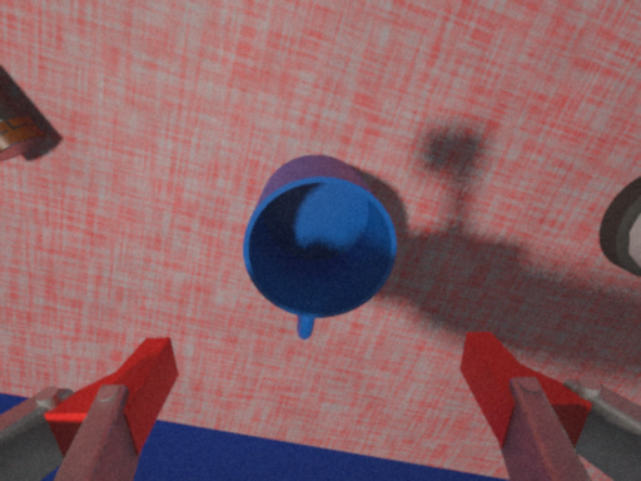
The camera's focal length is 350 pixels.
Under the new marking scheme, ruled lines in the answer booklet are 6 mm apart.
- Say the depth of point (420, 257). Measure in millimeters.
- Point (420, 257) sits 291 mm from the camera.
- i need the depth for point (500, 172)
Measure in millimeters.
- Point (500, 172) has a depth from the camera of 267 mm.
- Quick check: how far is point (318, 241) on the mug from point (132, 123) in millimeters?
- Taking depth into account, point (318, 241) on the mug and point (132, 123) are 157 mm apart.
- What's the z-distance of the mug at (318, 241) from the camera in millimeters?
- The camera depth at the mug at (318, 241) is 277 mm.
